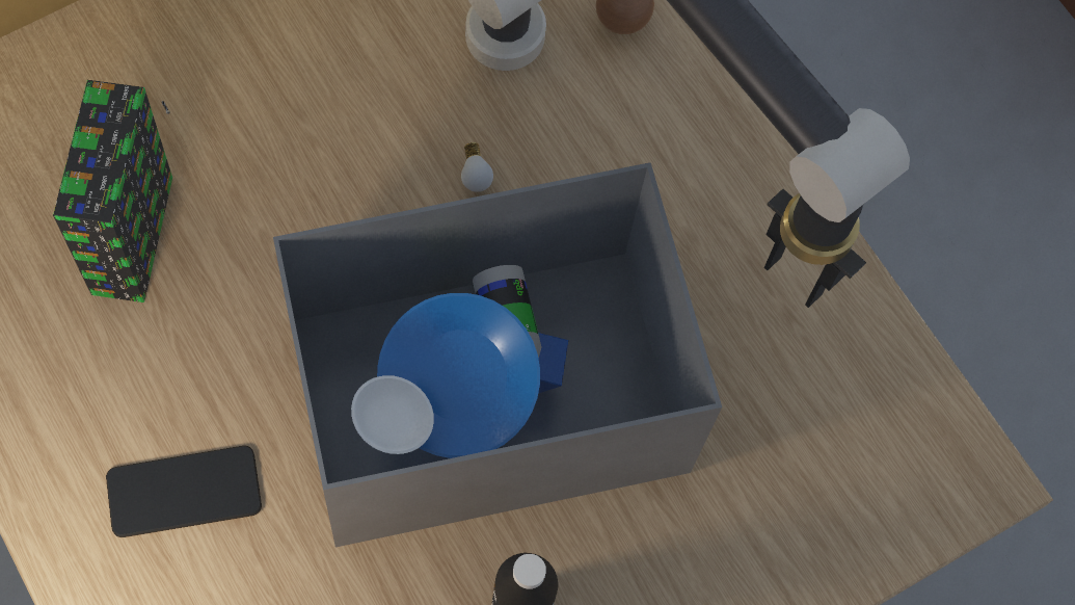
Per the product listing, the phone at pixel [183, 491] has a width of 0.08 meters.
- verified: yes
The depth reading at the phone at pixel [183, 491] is 1.97 meters.
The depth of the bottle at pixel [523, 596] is 1.76 meters.
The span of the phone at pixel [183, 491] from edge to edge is 0.08 meters.
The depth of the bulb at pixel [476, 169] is 2.08 meters.
